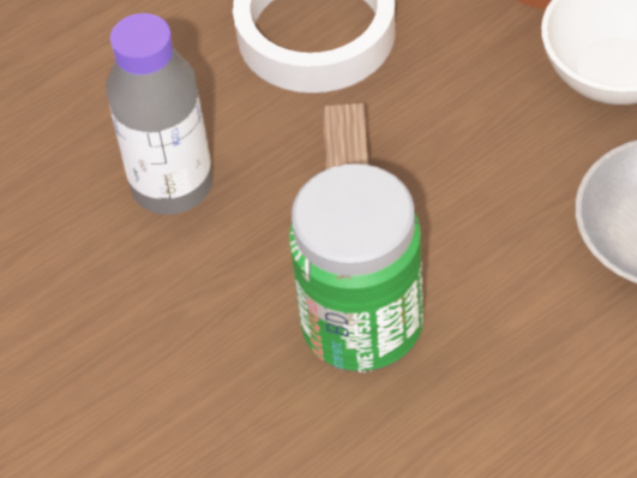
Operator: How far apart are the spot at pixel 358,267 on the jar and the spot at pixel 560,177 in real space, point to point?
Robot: about 19.3 cm
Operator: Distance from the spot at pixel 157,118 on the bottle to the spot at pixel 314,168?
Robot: about 11.7 cm
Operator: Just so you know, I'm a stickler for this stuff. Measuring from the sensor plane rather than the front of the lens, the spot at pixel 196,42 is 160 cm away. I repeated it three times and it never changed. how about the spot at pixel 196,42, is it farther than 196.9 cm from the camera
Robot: no
